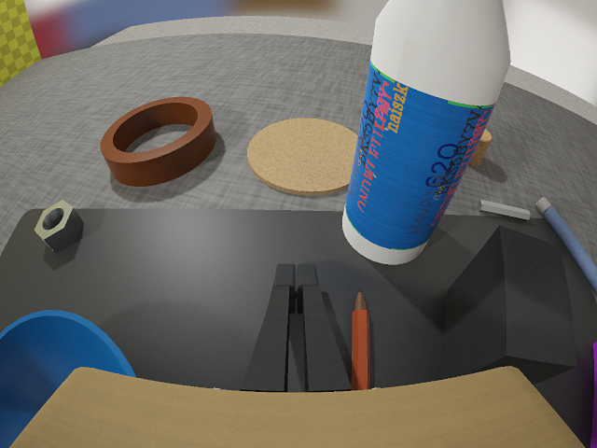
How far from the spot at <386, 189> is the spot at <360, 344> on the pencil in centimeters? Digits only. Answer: 7.2
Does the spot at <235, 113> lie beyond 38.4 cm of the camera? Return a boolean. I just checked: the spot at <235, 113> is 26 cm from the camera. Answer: False
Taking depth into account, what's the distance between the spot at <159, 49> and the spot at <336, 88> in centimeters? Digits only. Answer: 34.3
